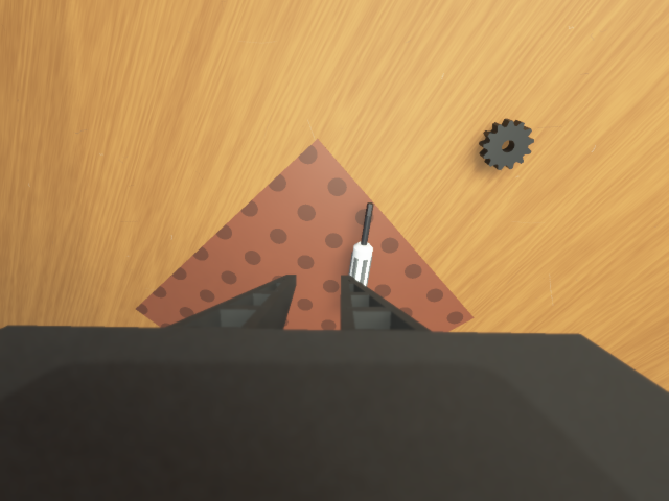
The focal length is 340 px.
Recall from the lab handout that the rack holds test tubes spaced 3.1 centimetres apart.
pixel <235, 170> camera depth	26.5 centimetres
